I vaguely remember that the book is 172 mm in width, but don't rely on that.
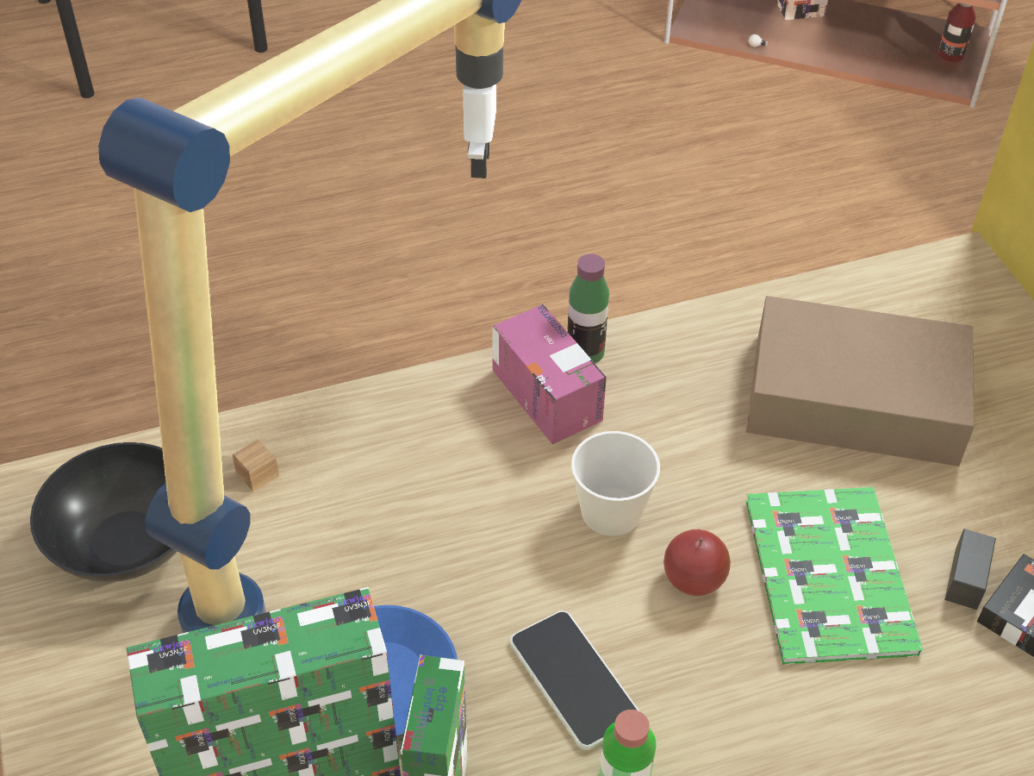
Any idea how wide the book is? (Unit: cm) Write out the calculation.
Depth ≈ 145.9 cm
Edges: (766, 590), (895, 561)
Size in pixels = √((895 − 766)² + (590 − 561)²) = 132 px
Focal length ≈ 1430 px
True size = depth × size in pixels ÷ focal length = 145.9 × 132 ÷ 1430 = 13.5 cm
